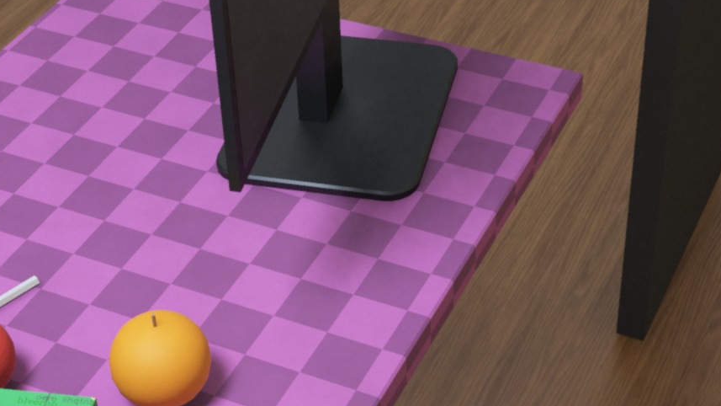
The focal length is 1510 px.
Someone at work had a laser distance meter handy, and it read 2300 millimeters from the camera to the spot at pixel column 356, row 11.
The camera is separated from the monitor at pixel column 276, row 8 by 769 millimeters.
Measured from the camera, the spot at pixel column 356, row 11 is 2300 millimeters away.
